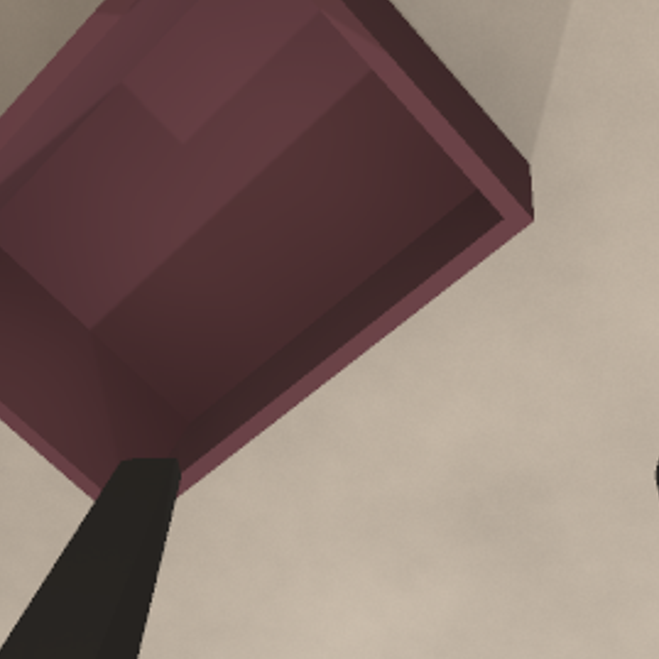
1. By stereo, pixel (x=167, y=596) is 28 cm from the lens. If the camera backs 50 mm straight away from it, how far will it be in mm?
330
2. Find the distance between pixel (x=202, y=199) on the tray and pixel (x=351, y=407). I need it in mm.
71
